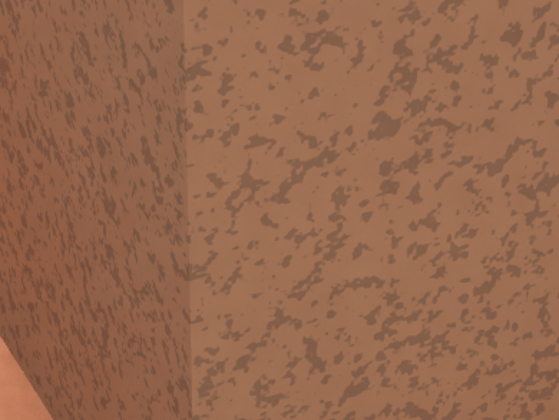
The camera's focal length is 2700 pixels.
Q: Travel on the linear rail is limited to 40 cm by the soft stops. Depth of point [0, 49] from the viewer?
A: 66.3 cm
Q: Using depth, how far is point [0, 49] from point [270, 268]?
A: 11.4 cm
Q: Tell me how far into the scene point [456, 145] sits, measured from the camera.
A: 59.1 cm
